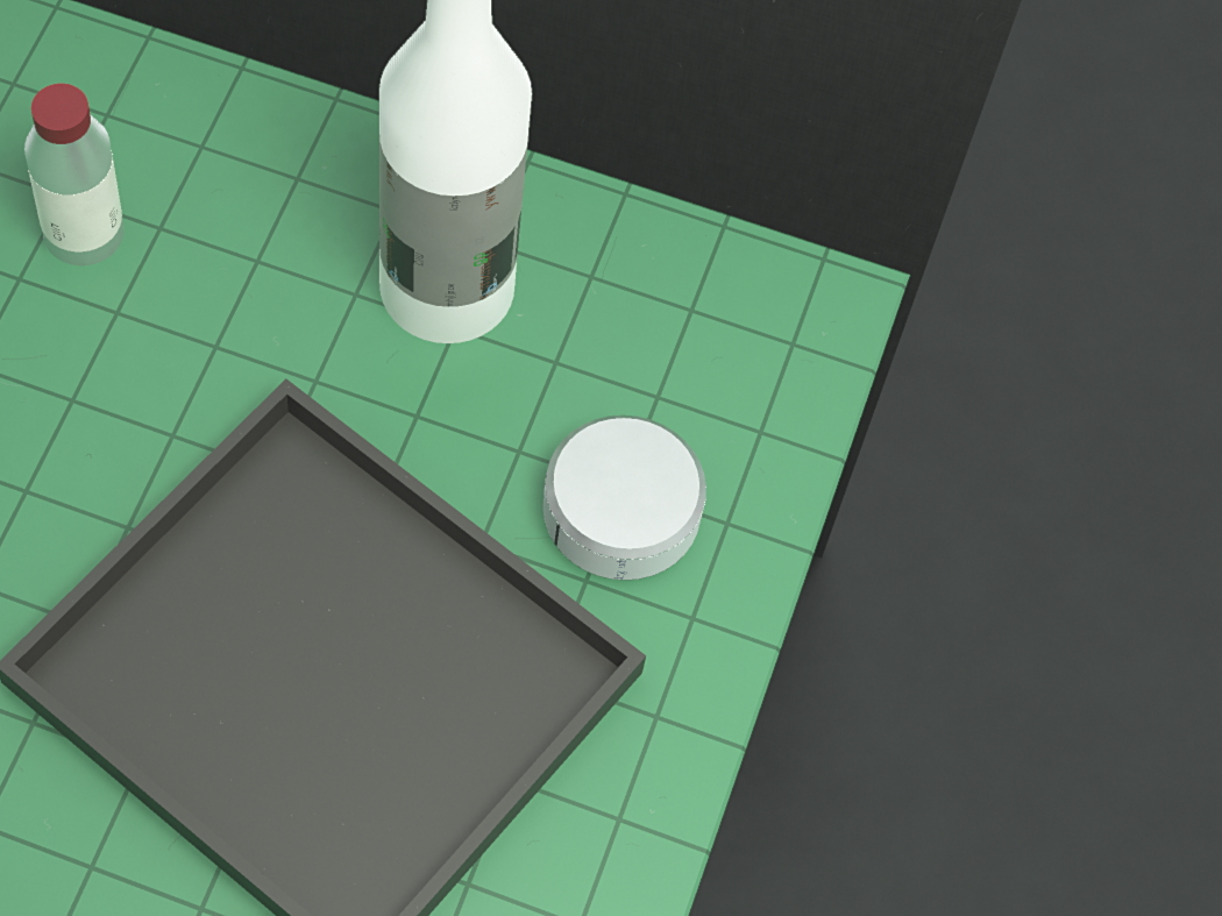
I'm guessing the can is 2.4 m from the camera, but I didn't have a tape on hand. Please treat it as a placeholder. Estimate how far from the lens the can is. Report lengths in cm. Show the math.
Real span ≈ 8.4 cm
Opposite edges: (546, 478), (700, 517)
Span in pixels = √((700 − 546)² + (517 − 478)²) = 159 px
Focal length ≈ 2580 px
Depth = focal length × real span ÷ span in pixels = 2580 × 8.4 ÷ 159 = 136.3 cm
